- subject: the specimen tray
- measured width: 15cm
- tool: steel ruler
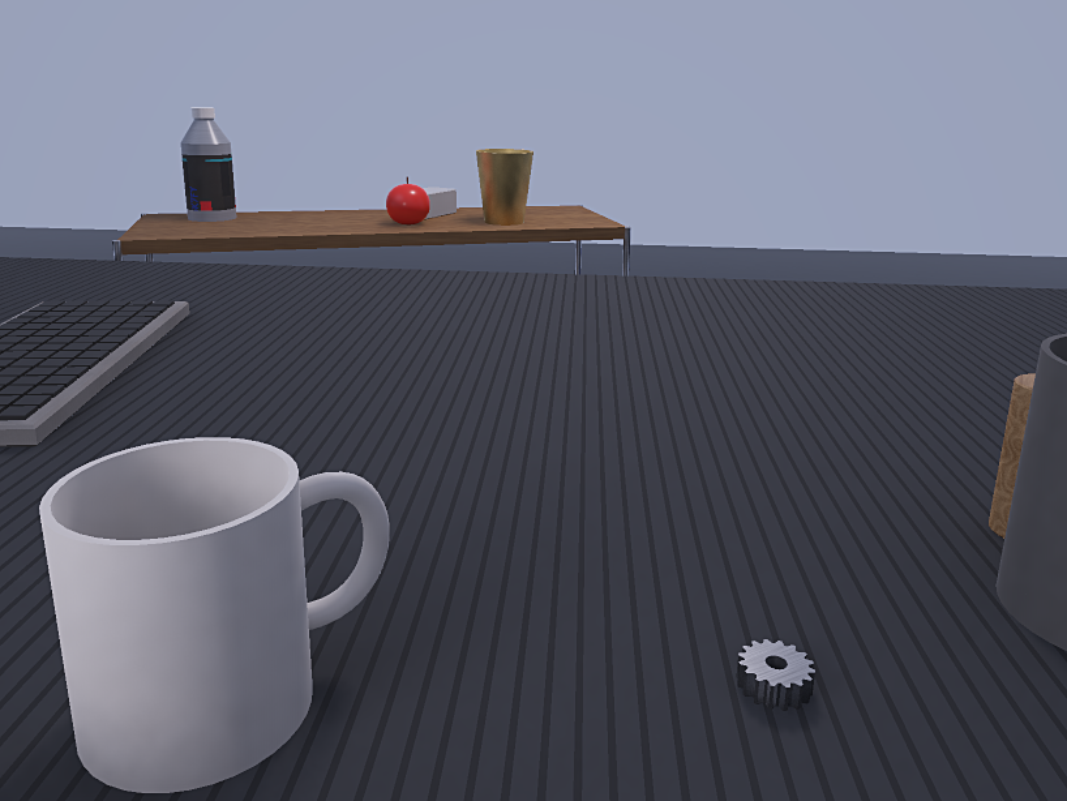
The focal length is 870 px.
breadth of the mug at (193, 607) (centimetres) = 10.7
